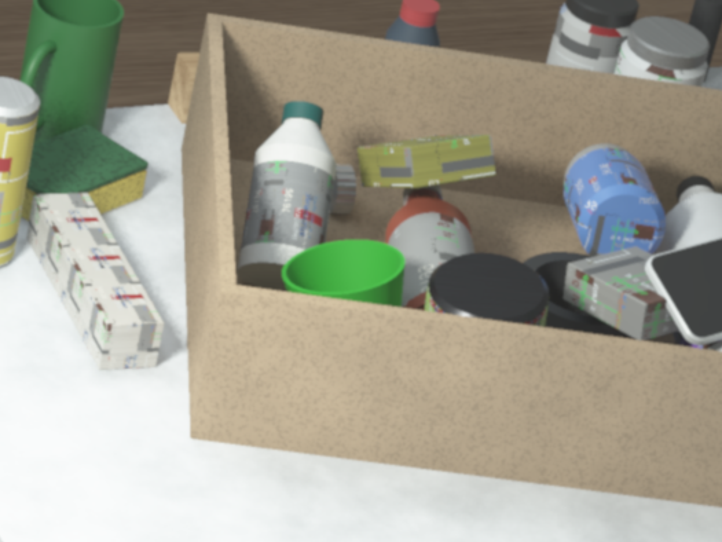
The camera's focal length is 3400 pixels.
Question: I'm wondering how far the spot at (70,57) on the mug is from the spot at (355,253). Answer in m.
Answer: 0.29 m

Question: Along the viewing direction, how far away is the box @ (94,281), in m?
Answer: 2.39 m

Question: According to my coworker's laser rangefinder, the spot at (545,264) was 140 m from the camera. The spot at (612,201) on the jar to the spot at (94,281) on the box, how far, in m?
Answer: 0.39 m

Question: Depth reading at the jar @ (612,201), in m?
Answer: 2.5 m

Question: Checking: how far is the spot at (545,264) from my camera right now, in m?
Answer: That 140 m doesn't fit this picture. I'd estimate 2.51 m.

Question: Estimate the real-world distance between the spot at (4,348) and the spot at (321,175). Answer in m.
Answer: 0.27 m

